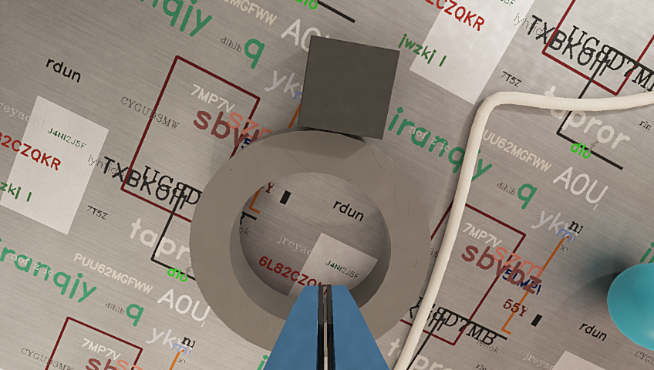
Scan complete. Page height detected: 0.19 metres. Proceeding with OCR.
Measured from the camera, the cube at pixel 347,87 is 0.17 metres away.
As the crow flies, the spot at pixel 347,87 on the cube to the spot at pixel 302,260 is 0.1 metres.
